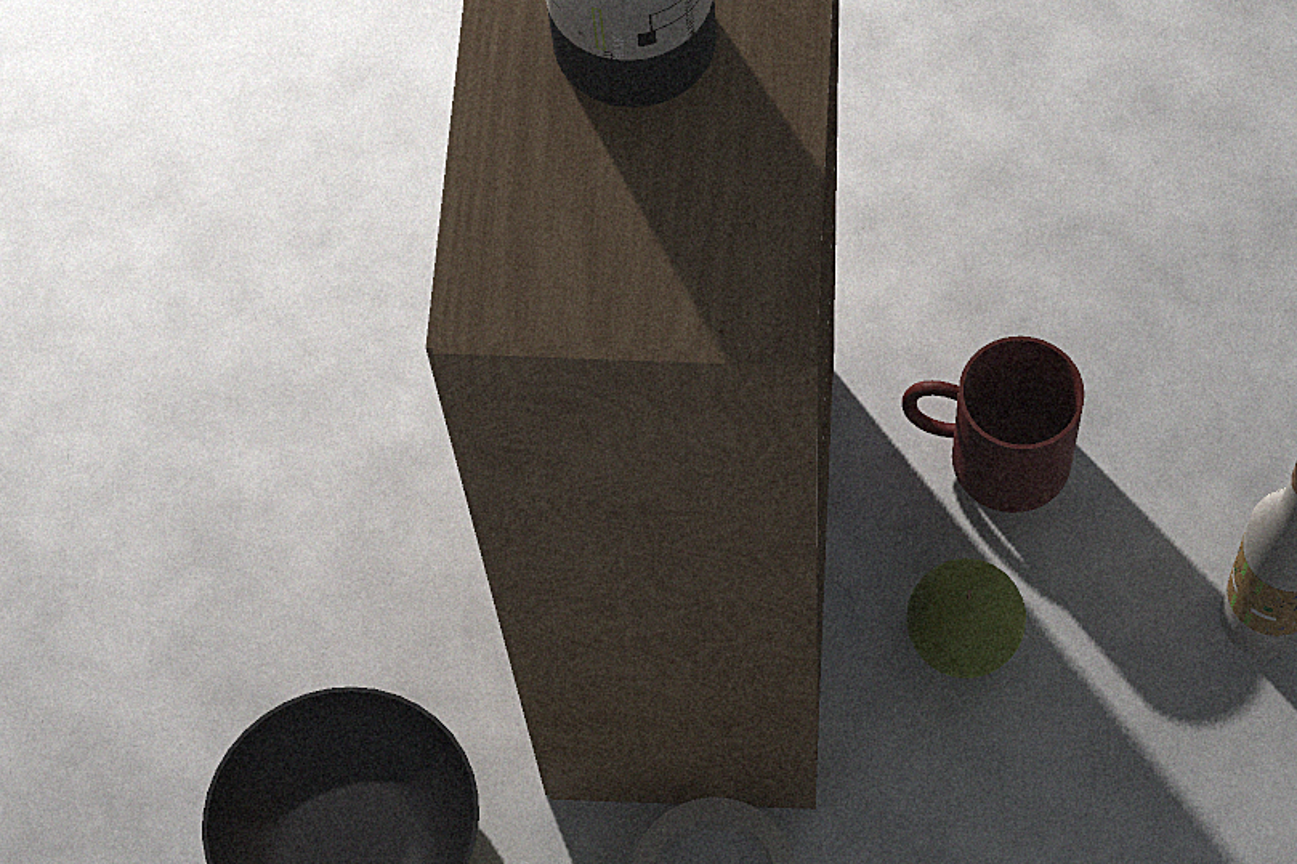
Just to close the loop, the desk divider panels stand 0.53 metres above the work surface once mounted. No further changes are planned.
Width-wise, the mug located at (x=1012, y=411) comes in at 0.1 metres.
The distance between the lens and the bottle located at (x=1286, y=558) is 1.75 metres.
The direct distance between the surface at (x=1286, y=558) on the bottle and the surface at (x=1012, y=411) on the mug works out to 0.27 metres.
